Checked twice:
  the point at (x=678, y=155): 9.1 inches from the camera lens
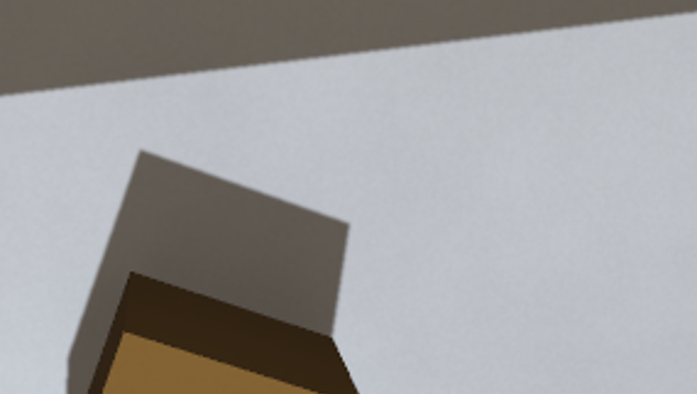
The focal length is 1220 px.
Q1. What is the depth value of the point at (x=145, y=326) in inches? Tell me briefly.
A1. 7.4 inches from the camera.

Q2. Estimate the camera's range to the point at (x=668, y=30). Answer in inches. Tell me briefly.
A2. Depth: 8.9 inches.

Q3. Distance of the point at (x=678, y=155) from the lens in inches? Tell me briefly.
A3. From what you told me, 9.1 inches.

